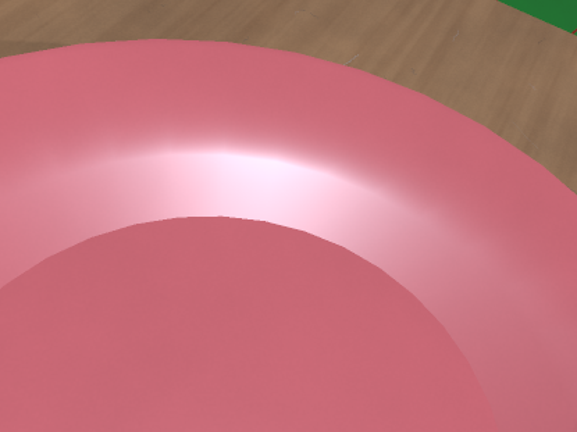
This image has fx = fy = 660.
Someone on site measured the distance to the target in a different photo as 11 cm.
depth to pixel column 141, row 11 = 24 cm.
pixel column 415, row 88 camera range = 24 cm.
